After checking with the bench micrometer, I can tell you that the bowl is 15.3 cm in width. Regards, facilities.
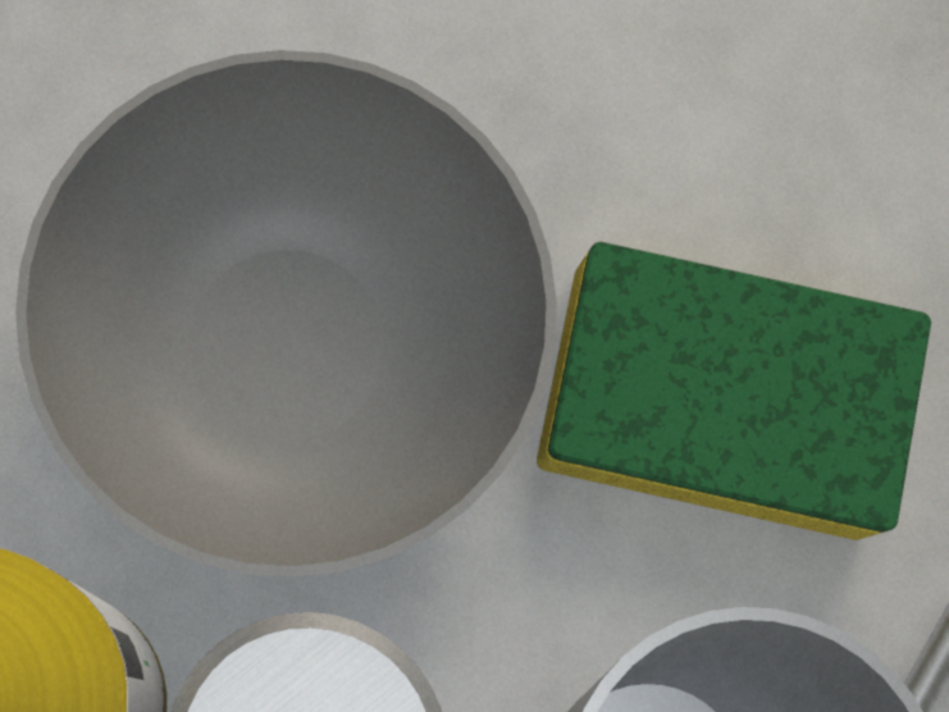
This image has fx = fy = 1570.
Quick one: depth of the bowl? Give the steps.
Physical size = 15.3 cm (given)
Edge pixels: (64, 165), (508, 461)
Apparent size = √((508 − 64)² + (461 − 165)²) = 534 px
Depth = focal length × physical size / apparent size = 1570 × 15.3 / 534 = 45.0 cm
